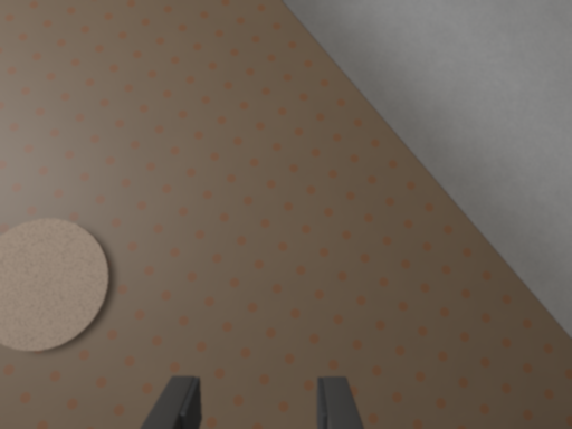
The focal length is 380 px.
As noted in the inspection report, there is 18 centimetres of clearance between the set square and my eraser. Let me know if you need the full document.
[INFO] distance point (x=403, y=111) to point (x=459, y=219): 110.4 centimetres
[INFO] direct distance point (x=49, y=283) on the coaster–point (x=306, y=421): 21.3 centimetres
